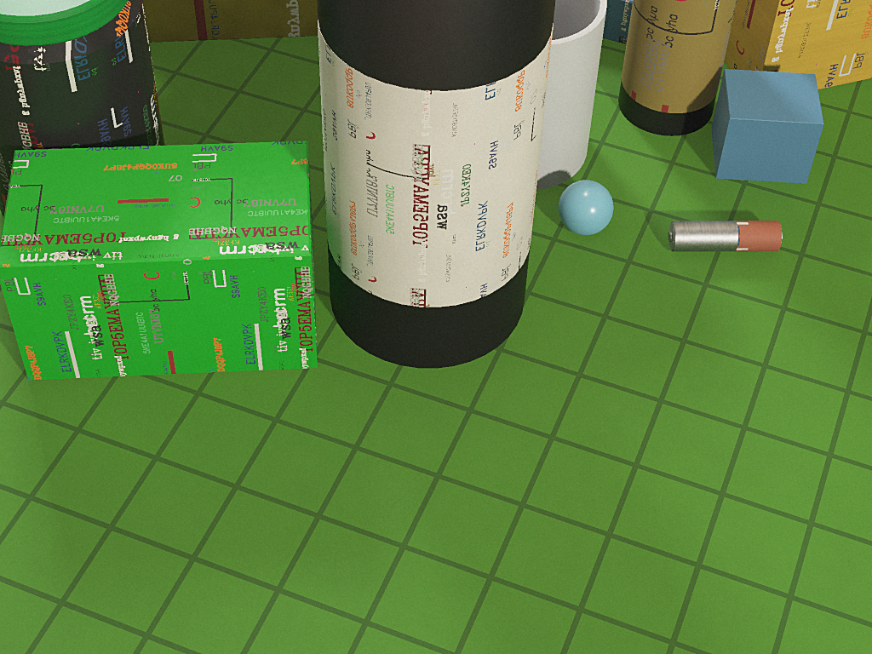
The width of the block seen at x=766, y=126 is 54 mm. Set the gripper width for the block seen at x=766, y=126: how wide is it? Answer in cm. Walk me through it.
True size = 5.4 cm (from the question)
There's nothing to calculate: the width is 5.4 cm.
